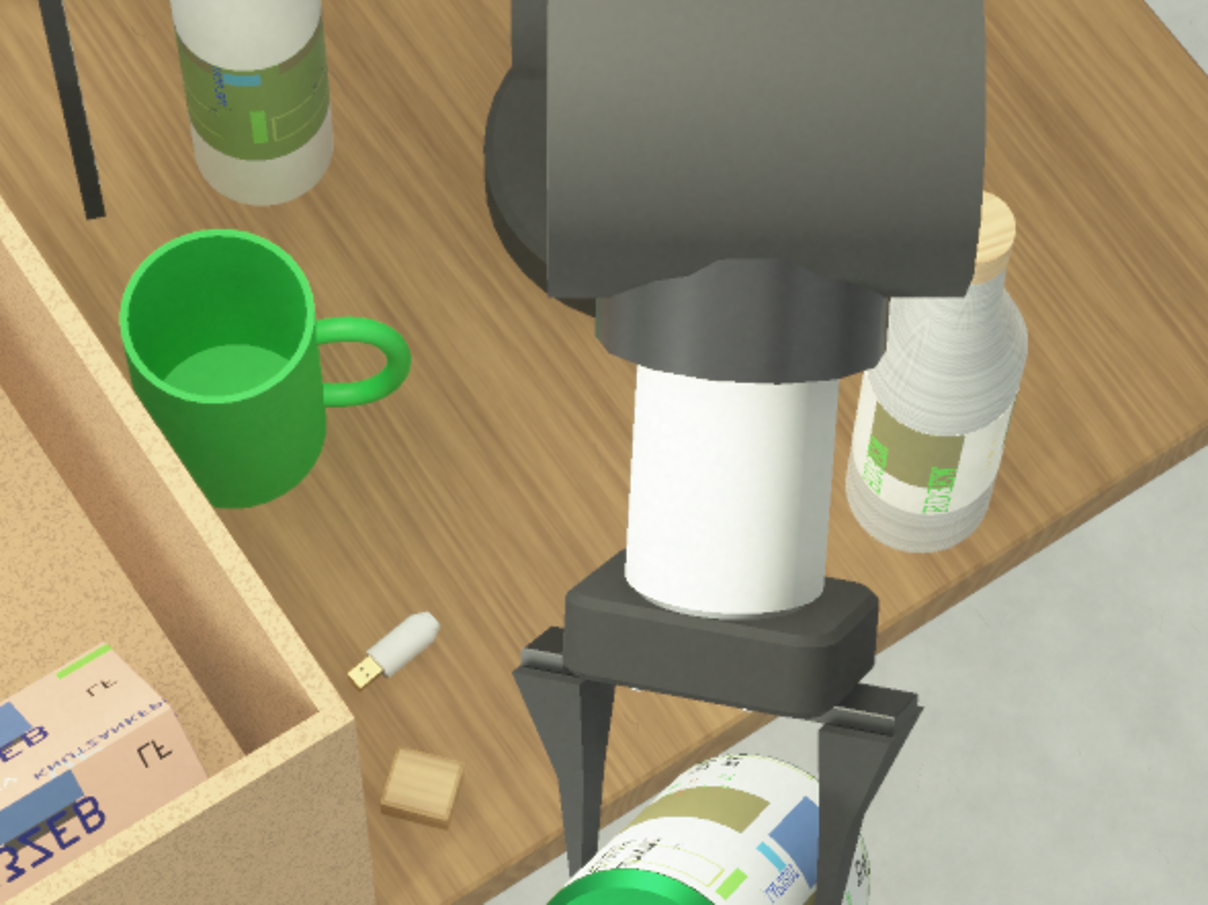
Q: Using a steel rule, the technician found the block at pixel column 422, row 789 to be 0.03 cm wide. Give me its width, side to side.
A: About 0.03 m, going by the photo. Is 0.03 cm a typo?
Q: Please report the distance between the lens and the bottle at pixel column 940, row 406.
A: 1.51 m
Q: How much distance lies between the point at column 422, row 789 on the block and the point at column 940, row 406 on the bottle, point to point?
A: 0.26 m
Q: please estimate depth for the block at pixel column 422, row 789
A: 1.58 m
